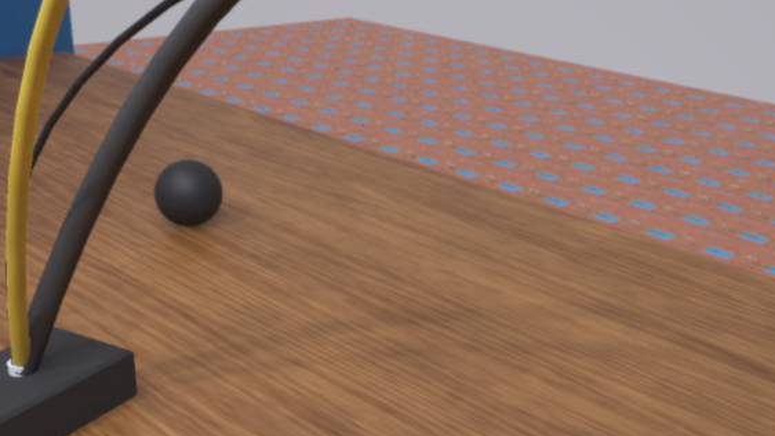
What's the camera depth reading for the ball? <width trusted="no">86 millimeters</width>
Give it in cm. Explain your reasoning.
Physical size ≈ 4.8 cm
Endpoints: (164, 169), (211, 215)
Size in the image = sqrt((211 - 164)^2 + (215 - 169)^2) = 66 px
Focal length ≈ 1040 px
Depth = focal length * physical size / size in the image = 1040 * 4.8 / 66 = 75.6 cm
